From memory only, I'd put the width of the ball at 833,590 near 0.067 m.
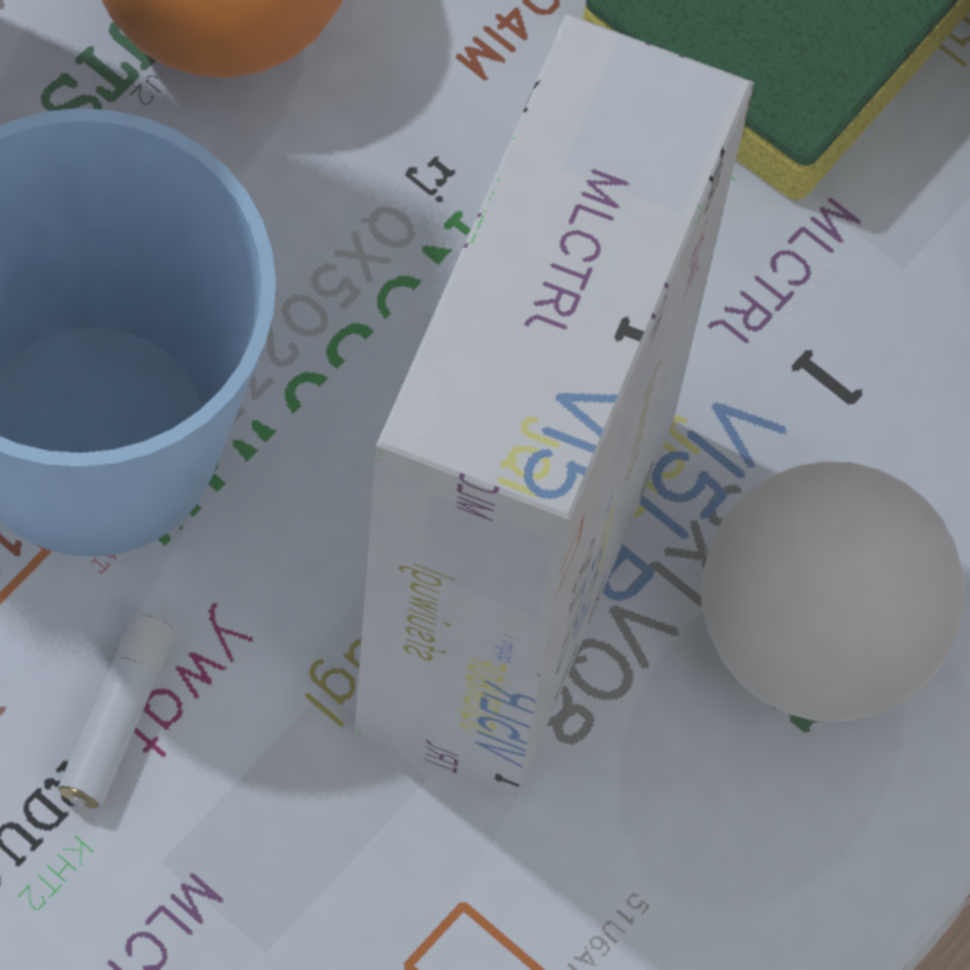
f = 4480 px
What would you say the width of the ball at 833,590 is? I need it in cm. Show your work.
Distance ≈ 96.6 cm
Edges: (716, 648), (949, 532)
Size in pixels = √((949 - 716)² + (648 - 532)²) = 260 px
Physical size = distance · size in pixels / focal length = 96.6 · 260 / 4480 = 5.6 cm
